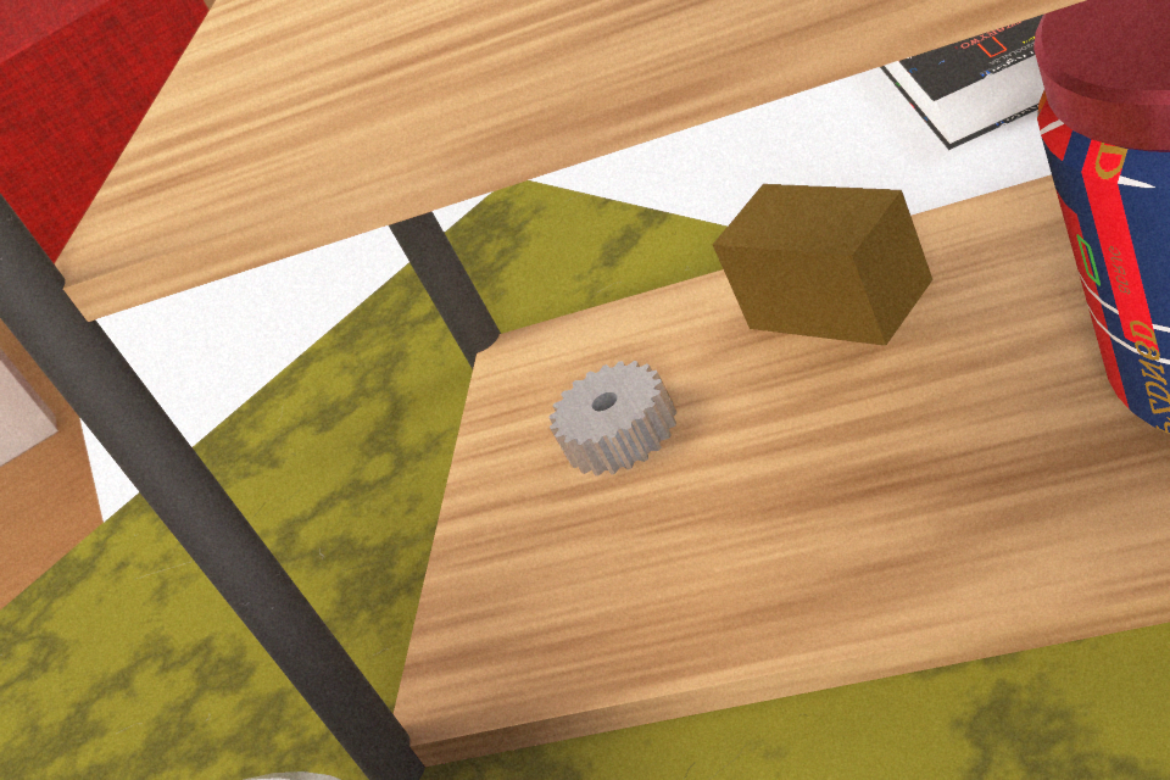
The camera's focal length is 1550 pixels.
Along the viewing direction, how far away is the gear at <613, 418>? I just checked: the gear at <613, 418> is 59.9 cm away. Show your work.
Distance from the camera = 59.9 cm (from the question)
No estimate is needed, so the answer is 59.9 cm.
